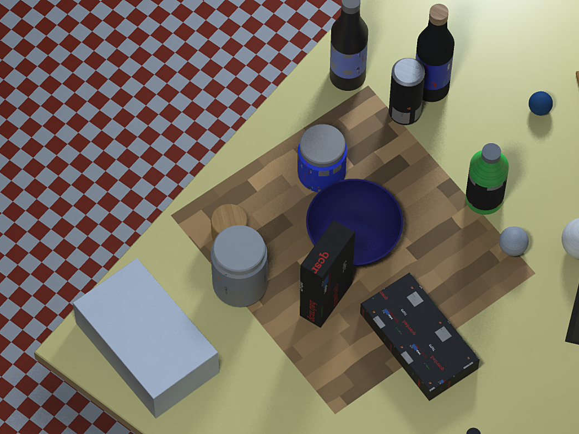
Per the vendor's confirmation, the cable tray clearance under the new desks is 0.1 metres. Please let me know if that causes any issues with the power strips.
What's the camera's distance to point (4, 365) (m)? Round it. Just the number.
4.6
